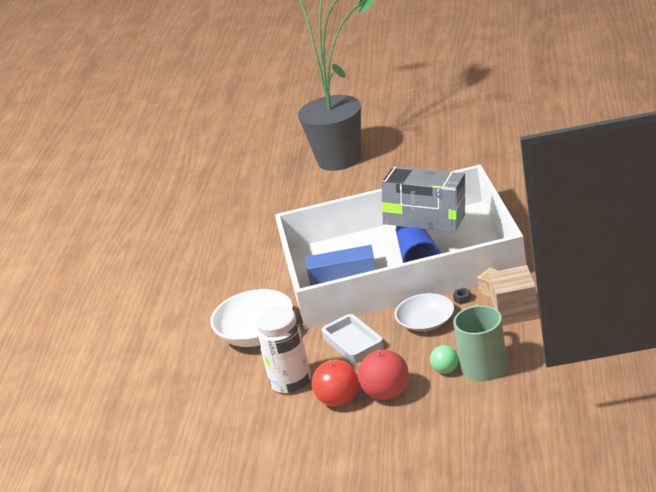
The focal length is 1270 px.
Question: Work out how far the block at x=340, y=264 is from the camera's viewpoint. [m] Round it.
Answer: Around 2.2 m

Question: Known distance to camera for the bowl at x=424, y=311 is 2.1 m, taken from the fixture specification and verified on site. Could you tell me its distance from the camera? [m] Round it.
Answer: 2.1 m

